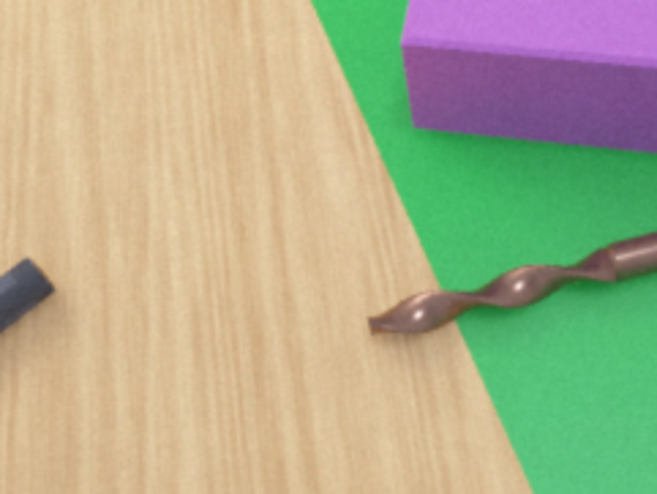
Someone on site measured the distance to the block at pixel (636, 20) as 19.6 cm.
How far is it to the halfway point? 9.8 cm
